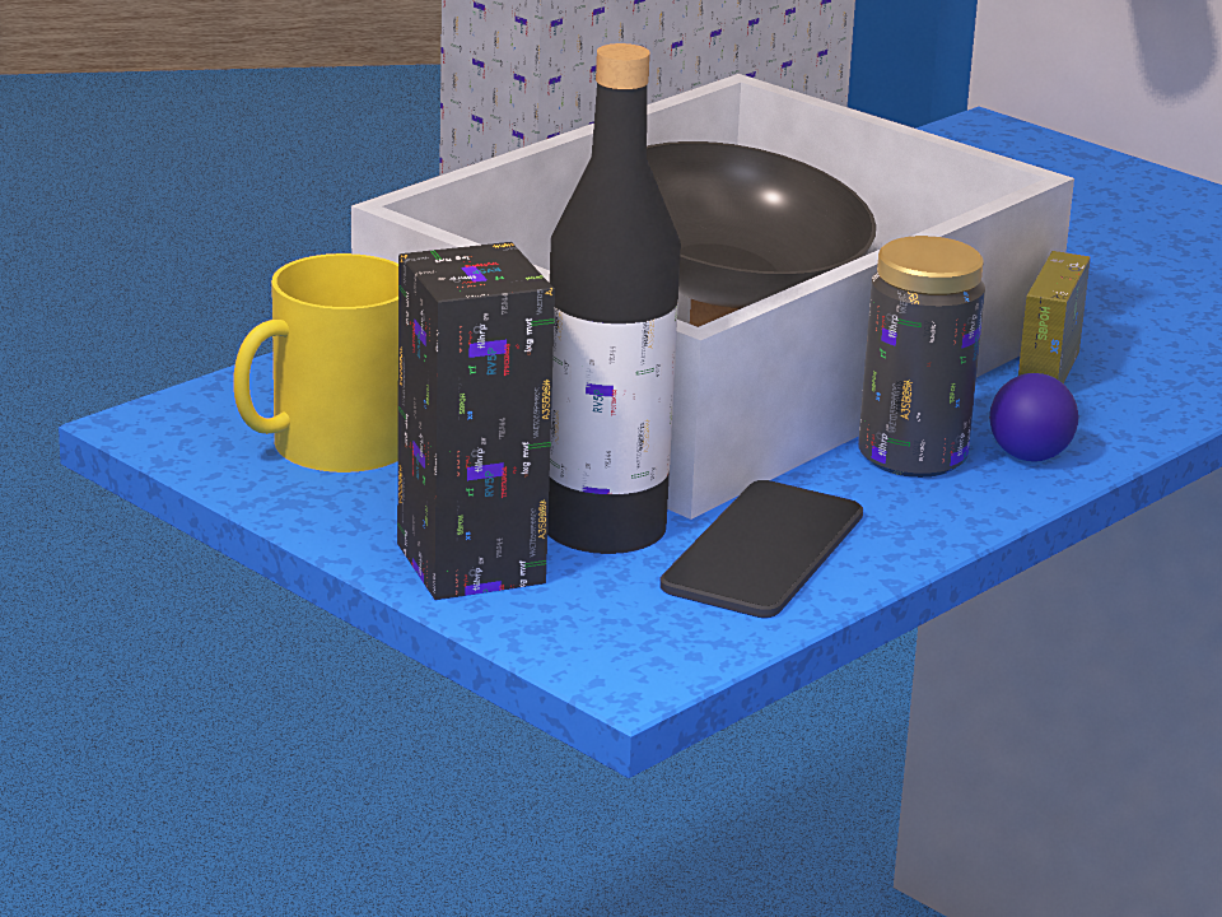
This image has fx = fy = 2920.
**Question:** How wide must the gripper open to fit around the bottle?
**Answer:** 0.07 meters

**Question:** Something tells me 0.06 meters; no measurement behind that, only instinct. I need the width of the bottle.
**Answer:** 0.07 meters

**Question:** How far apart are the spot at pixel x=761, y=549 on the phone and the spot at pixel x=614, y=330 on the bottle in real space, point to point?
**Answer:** 0.17 meters

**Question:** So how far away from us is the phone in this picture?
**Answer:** 1.74 meters

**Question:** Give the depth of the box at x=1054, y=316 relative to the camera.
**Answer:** 1.94 meters

